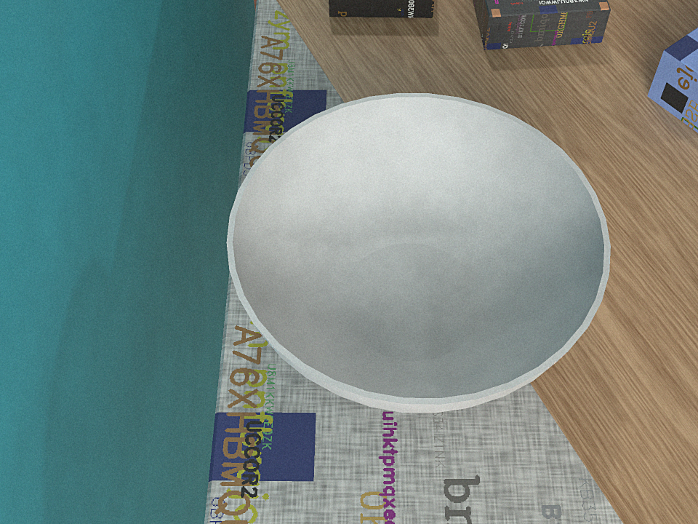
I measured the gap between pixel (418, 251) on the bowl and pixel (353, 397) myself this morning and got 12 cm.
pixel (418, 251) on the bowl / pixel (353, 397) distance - 12 cm
